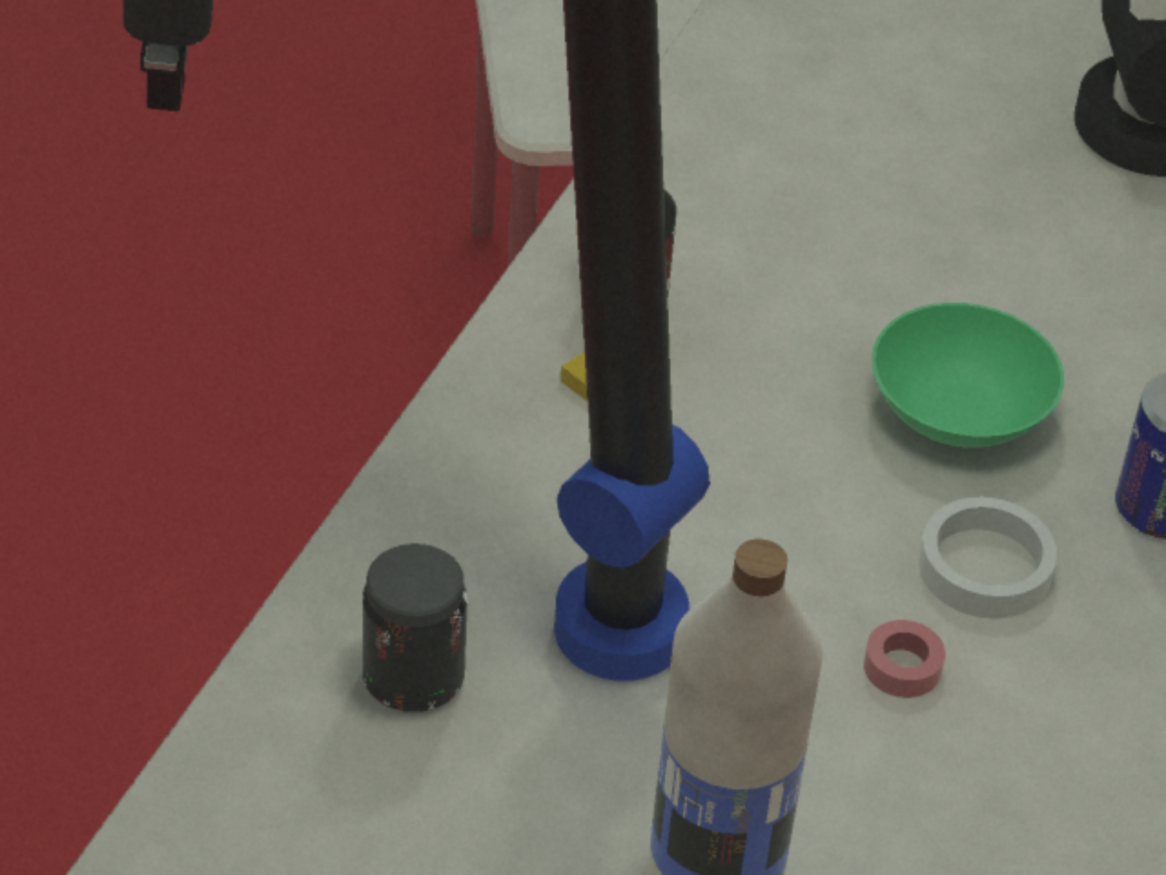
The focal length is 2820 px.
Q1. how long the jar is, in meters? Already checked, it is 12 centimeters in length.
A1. It's 0.12 meters long.

